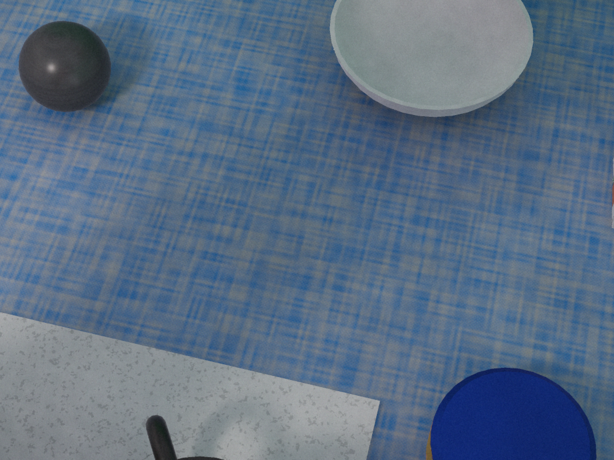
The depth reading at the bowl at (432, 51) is 73cm.
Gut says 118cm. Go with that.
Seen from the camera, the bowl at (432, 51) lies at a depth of 73cm.
